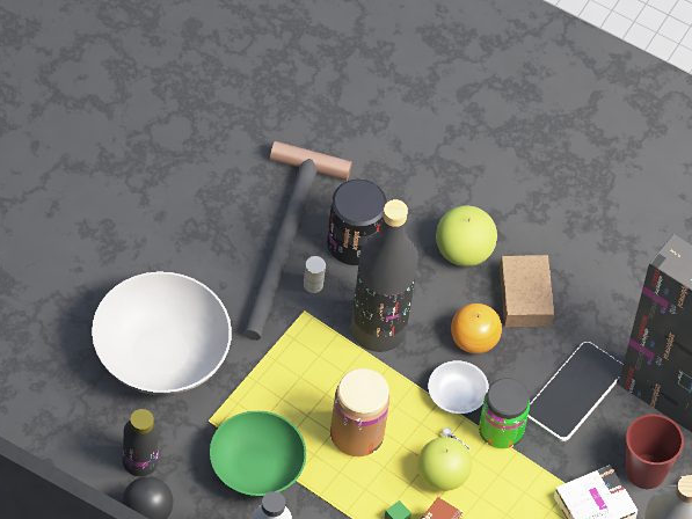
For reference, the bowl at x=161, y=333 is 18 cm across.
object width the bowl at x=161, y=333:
18 cm
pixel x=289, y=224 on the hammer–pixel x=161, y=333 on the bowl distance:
23 cm
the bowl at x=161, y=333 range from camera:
522 cm
